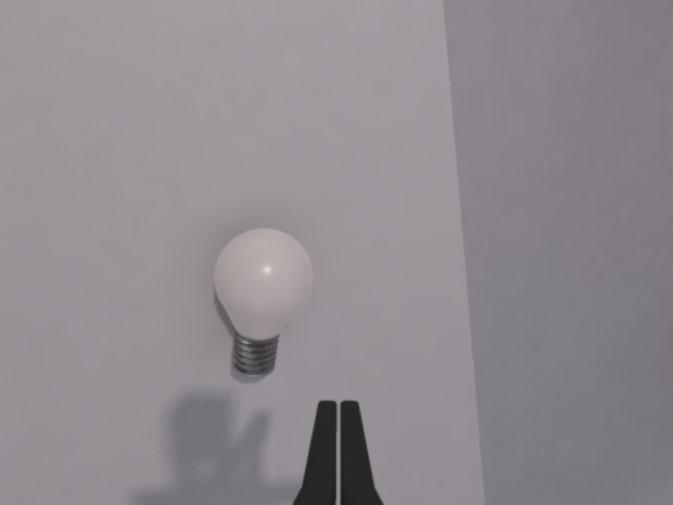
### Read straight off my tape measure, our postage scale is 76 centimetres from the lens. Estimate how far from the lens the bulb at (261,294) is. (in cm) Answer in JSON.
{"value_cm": 19.6}

